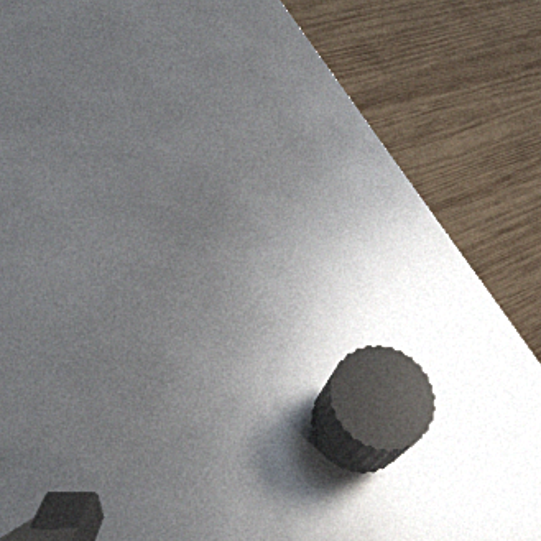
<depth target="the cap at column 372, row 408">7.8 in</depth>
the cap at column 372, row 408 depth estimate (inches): 7.8
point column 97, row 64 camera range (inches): 11.4
